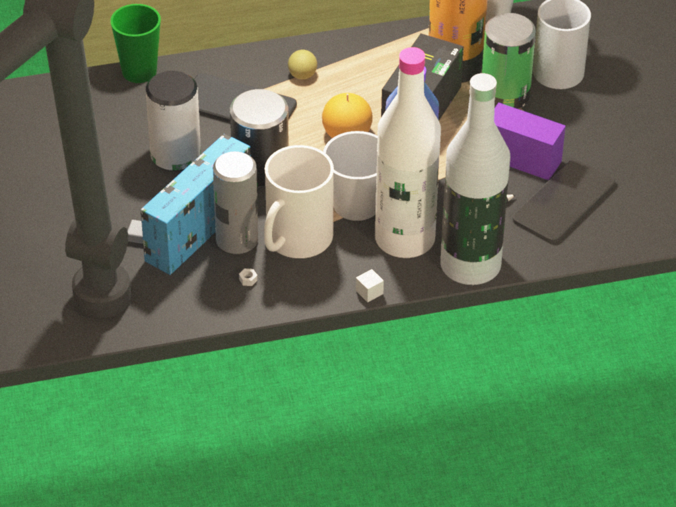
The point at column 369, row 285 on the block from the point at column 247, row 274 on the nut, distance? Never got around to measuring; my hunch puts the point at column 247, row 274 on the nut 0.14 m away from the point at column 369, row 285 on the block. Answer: 0.16 m
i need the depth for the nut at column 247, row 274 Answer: 2.82 m
